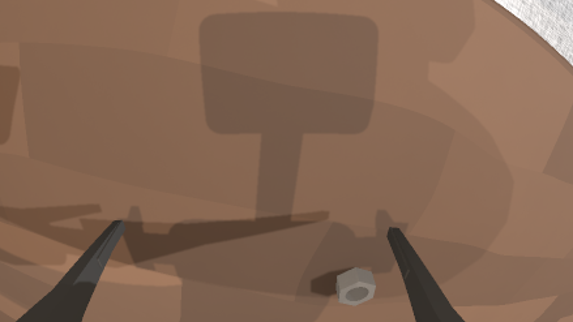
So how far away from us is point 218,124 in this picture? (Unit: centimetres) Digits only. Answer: 10.5
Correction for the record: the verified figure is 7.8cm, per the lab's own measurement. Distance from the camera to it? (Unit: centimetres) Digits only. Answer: 7.8
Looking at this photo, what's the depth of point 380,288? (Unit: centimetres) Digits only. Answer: 11.4
